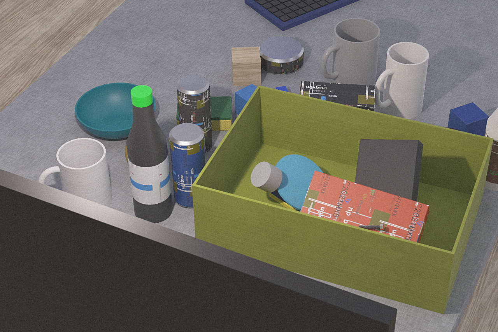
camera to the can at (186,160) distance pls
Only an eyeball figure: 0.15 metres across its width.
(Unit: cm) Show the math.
True size: about 5.1 cm
Edge pixels: (171, 166), (205, 163)
Size in the image = sqrt((205 - 171)^2 + (166 - 163)^2) = 34 px
Focal length: about 990 px
Depth = focal length * true size / size in the image = 990 * 5.1 / 34 = 148.5 cm
